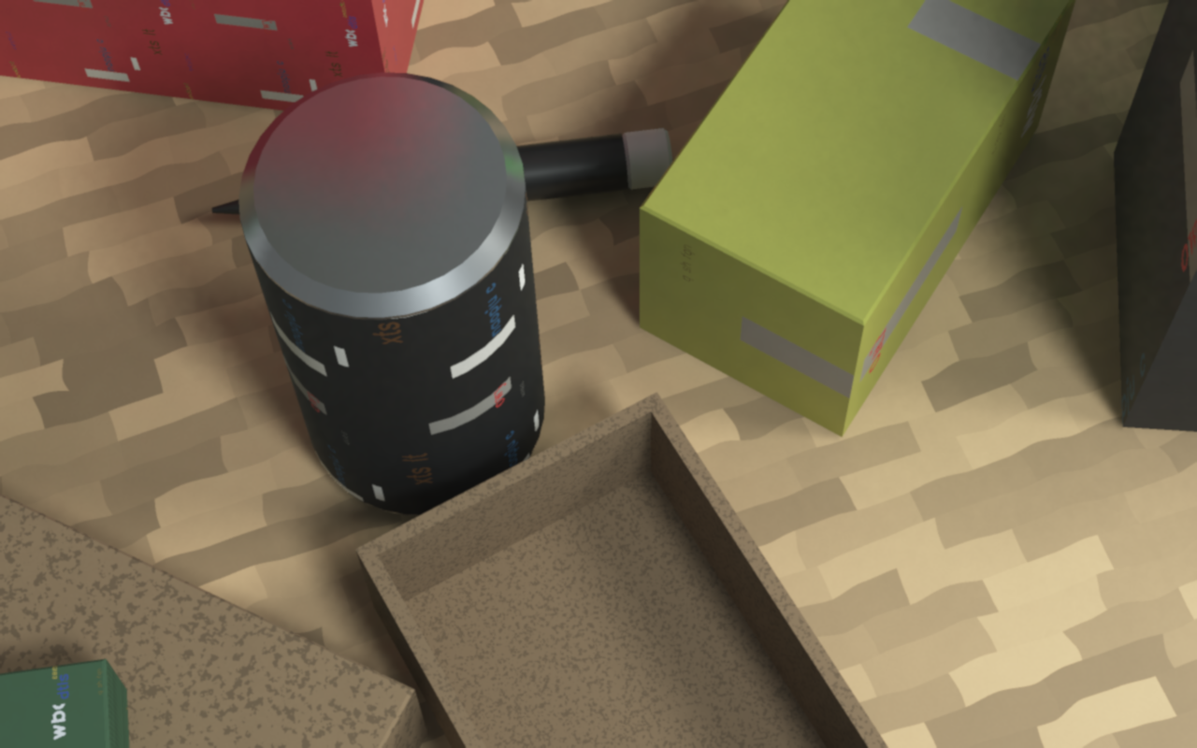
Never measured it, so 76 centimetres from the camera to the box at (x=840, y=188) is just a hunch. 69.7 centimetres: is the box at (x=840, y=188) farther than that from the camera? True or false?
false

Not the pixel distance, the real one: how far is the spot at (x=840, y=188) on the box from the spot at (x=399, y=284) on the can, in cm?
13.2

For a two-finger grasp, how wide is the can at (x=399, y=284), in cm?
6.5

